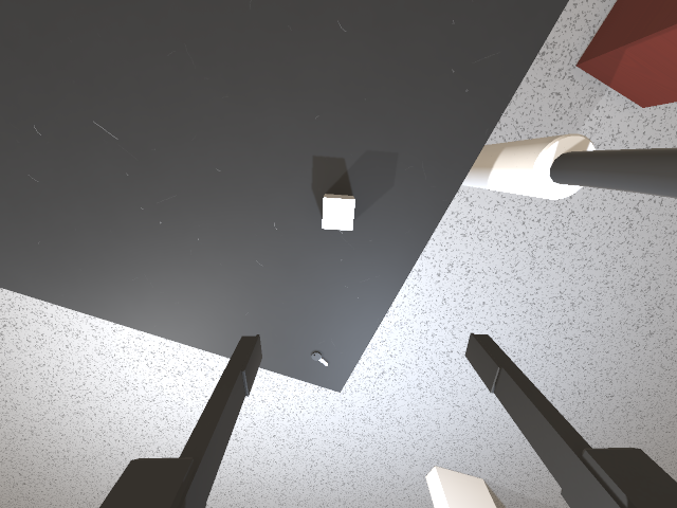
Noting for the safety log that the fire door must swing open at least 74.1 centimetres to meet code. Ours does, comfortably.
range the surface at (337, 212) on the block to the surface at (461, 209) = 90.8 centimetres.
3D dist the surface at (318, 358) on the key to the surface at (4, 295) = 172.3 centimetres.
